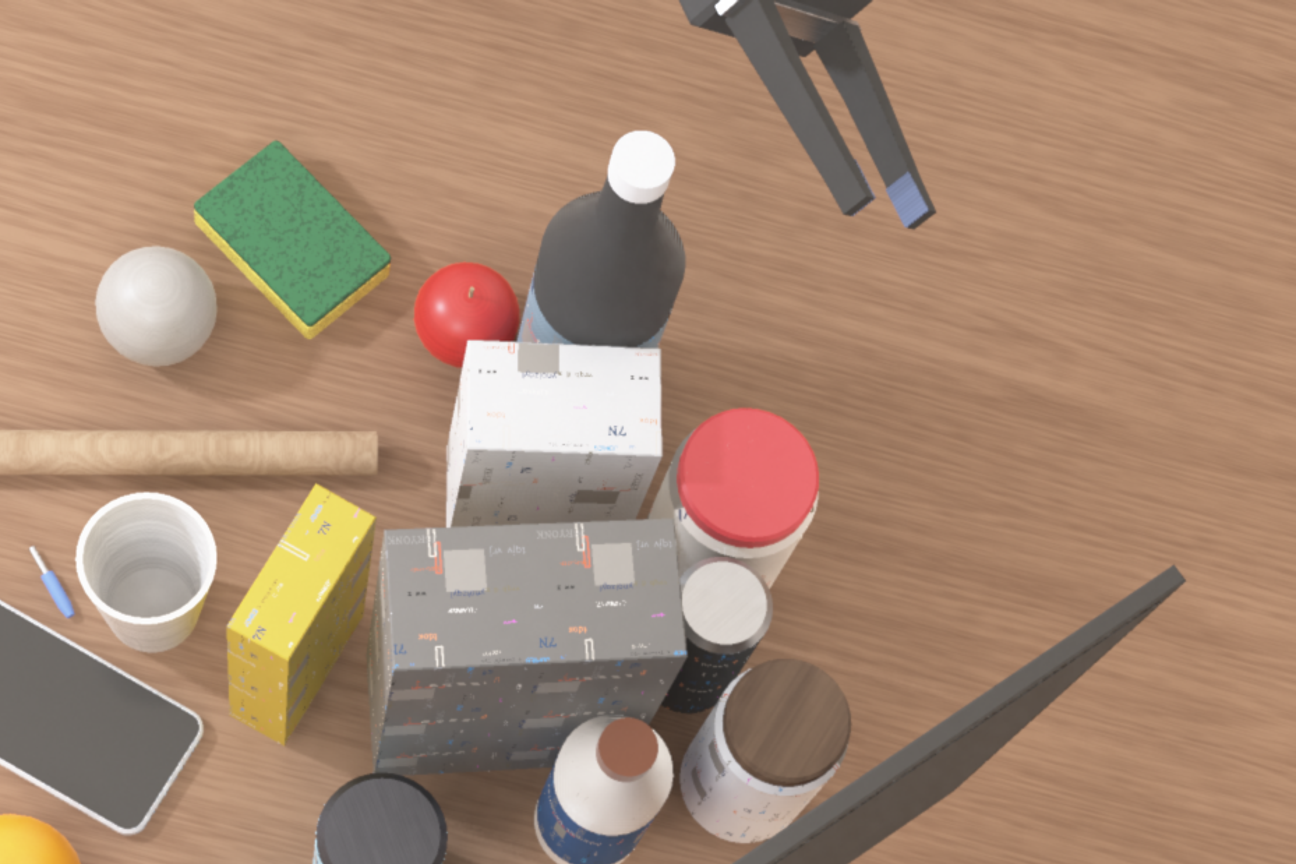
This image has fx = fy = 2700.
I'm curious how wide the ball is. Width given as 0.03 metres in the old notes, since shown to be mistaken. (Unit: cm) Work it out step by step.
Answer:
Distance from the camera: about 149.2 cm
Edge pixels: (96, 306), (215, 306)
Apparent size = 215 - 96 = 119 px
Real size = distance from the camera * apparent size / focal length = 149.2 * 119 / 2700 = 6.6 cm
